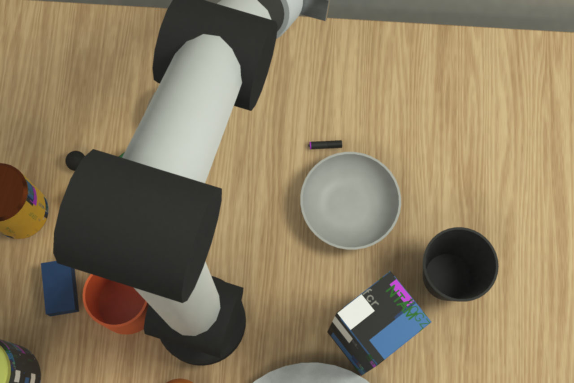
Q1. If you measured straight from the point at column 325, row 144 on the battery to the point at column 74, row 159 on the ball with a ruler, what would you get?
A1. ~334 mm

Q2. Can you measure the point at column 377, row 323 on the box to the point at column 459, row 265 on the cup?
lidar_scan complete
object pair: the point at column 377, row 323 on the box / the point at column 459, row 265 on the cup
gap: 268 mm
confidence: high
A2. 268 mm

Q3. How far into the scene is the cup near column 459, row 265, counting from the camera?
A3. ~1236 mm

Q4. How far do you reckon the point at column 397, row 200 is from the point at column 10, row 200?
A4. ~507 mm

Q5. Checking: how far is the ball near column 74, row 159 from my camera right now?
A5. ~1246 mm

